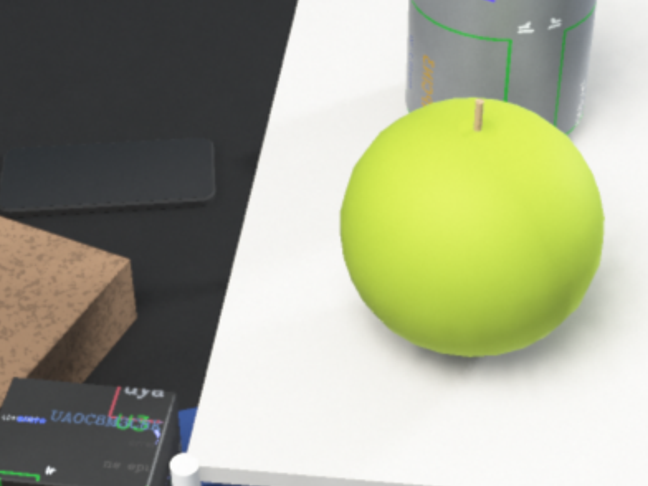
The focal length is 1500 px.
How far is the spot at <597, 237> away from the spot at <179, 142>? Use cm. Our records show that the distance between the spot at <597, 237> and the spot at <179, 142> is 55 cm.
55 cm

